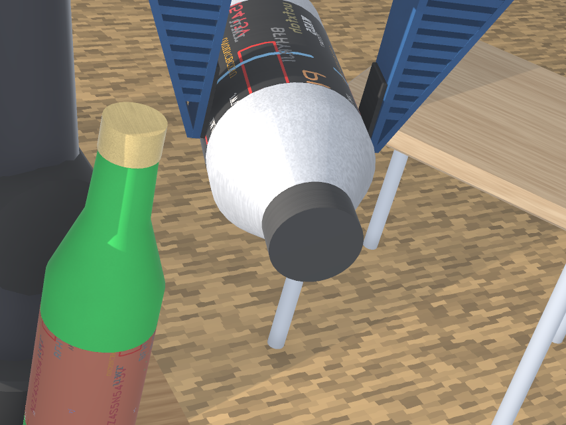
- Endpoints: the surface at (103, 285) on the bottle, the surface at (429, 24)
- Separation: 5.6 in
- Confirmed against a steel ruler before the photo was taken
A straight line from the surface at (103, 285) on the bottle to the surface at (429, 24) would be 5.6 in long.
